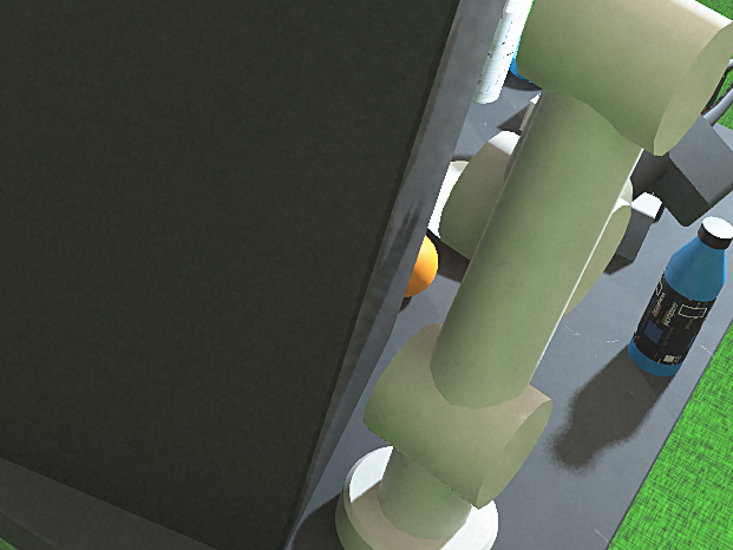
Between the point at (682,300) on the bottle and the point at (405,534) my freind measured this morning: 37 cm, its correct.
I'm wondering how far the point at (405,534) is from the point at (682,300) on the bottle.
37 cm

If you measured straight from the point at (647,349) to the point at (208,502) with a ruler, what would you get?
Roughly 47.9 cm

